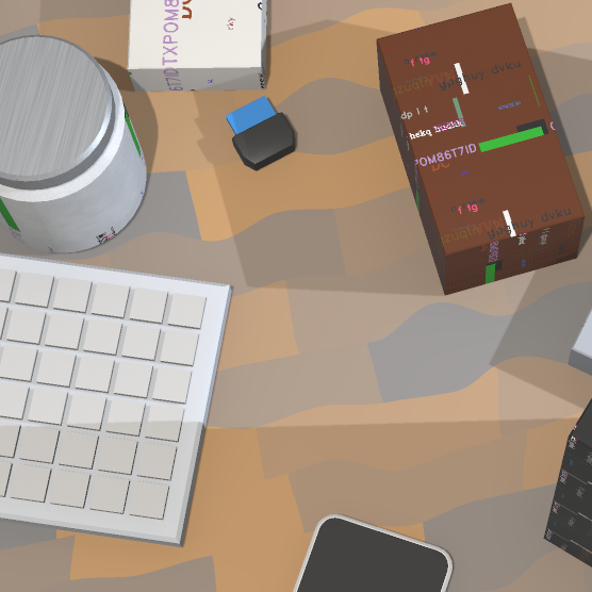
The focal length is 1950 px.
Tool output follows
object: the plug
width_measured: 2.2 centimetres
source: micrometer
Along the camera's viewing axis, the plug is 73.3 centimetres out.
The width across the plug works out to 2.2 centimetres.
